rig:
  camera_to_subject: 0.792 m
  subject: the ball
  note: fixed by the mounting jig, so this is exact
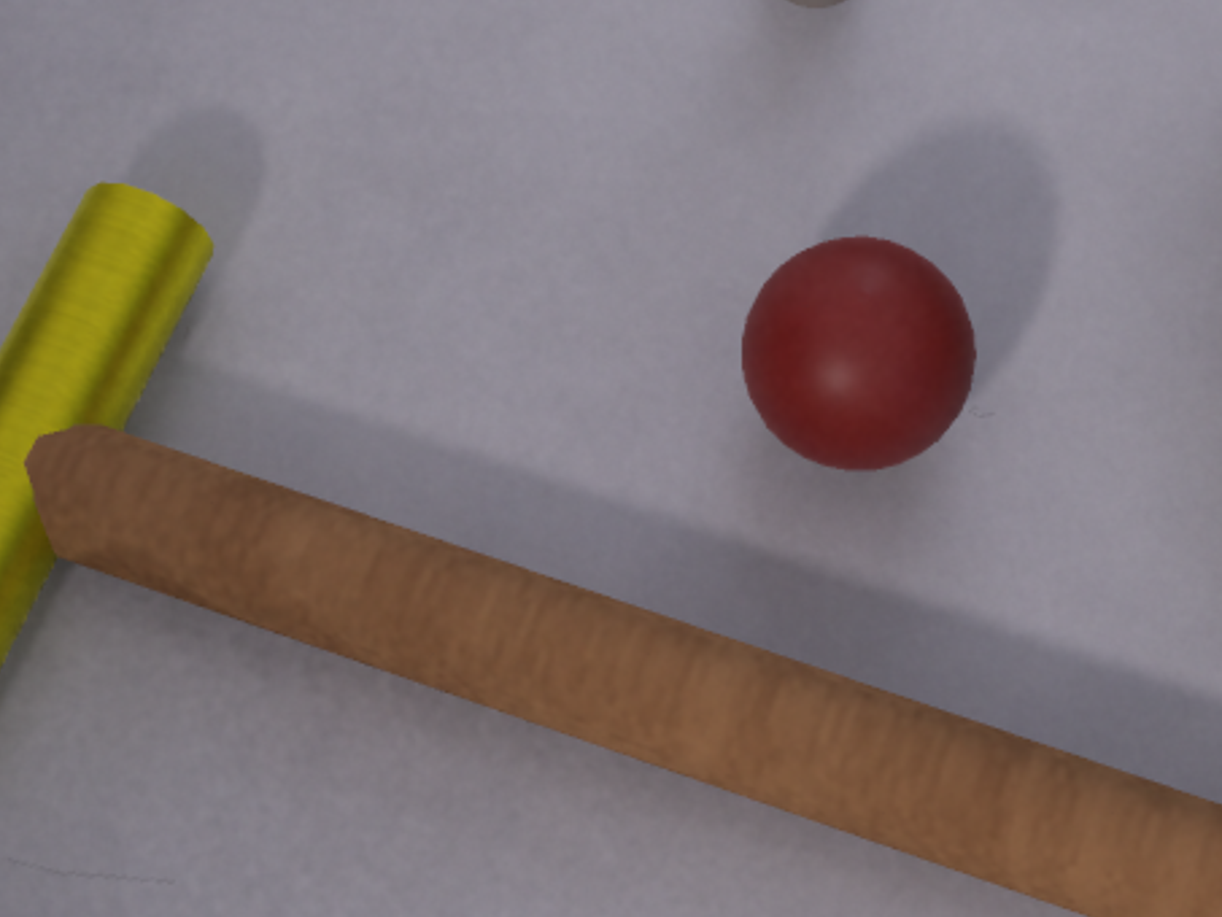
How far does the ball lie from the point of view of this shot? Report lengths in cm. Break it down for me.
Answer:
Distance = 79.2 cm, as given
So the depth is 79.2 cm.
